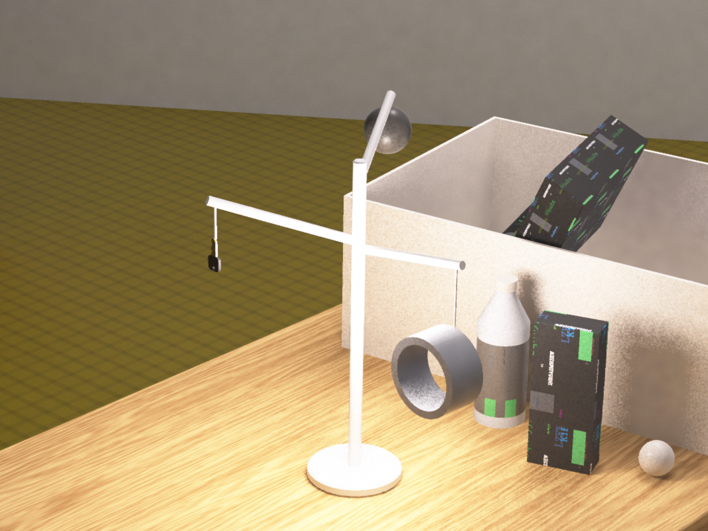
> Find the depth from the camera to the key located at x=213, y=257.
I'd estimate 2.23 m.
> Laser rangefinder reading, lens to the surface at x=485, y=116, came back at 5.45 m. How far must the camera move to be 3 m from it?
Going by the figure you gave, it's 2.45 m.
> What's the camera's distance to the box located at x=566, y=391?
2.37 m.
